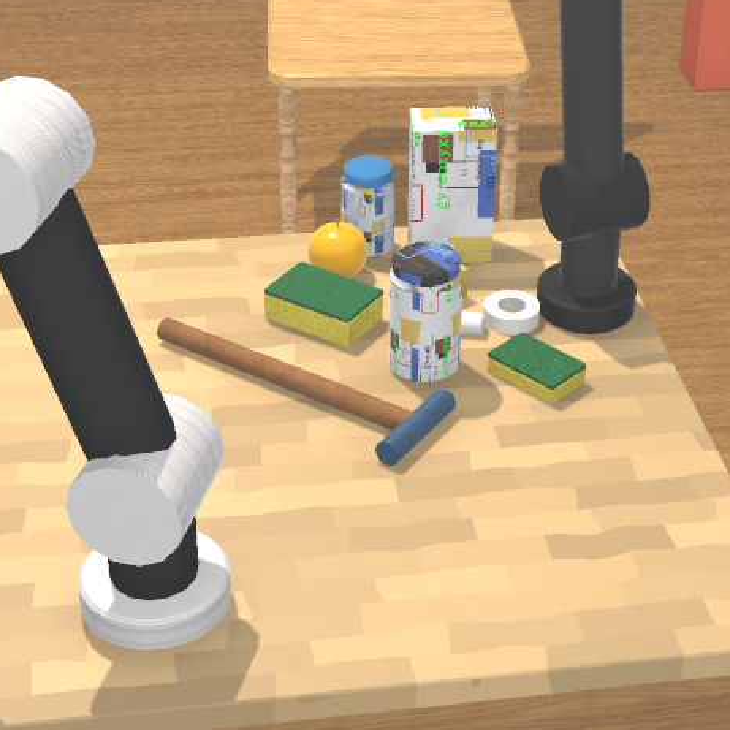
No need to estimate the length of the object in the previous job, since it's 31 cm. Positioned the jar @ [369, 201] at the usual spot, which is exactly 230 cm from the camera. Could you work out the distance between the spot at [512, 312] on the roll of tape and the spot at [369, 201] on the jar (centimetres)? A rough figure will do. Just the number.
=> 25
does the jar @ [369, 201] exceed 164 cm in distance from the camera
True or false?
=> True.
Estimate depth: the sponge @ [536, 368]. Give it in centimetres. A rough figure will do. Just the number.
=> 208
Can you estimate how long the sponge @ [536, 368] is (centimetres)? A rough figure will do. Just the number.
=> 11
